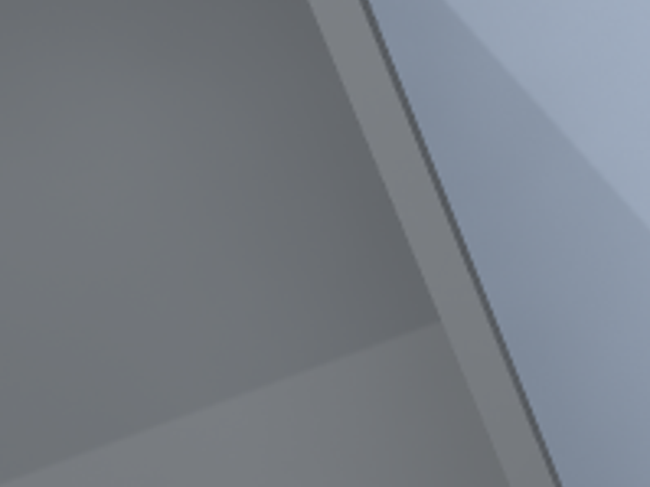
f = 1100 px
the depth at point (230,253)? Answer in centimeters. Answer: 16.1 centimeters.
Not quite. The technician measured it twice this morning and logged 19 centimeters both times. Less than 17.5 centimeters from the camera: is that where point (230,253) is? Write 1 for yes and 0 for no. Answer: 0
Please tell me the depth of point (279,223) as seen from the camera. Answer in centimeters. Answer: 18.8 centimeters.
